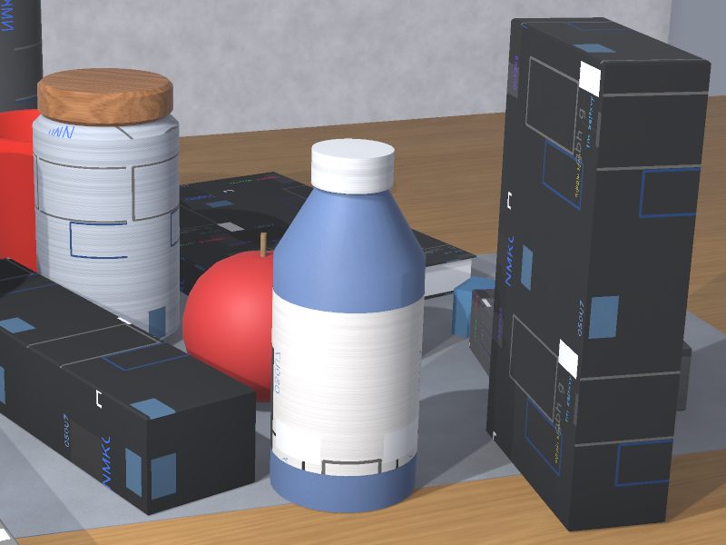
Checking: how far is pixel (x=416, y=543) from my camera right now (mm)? 575 millimetres
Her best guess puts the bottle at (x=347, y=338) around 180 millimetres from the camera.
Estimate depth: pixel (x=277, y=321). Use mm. 590 millimetres
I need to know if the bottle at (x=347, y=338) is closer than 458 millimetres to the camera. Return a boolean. false
